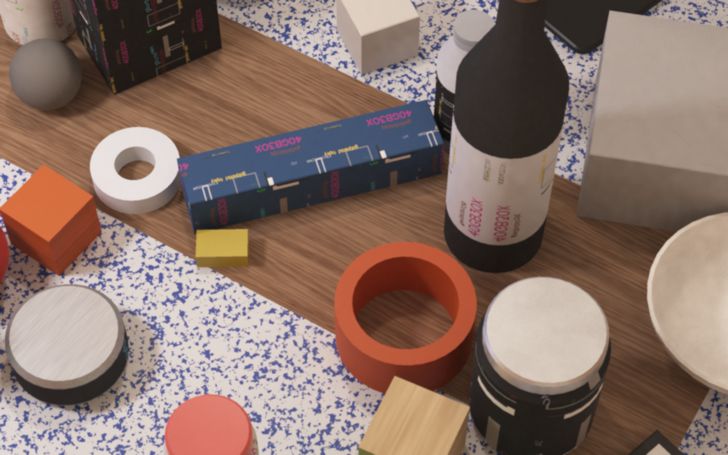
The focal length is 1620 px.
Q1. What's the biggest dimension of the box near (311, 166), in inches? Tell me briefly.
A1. I'd say 7.9 inches.

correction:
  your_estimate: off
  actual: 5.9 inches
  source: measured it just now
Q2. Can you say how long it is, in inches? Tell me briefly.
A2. It's 5.9 inches long.

